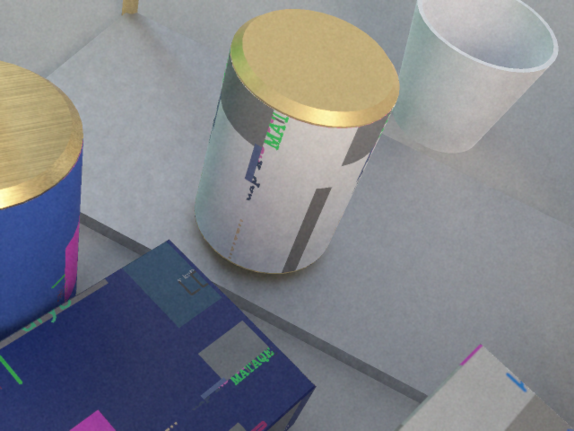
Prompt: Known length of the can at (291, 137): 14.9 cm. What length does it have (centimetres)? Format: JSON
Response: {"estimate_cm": 14.9}

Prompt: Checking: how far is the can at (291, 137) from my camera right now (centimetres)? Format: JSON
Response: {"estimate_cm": 34.4}

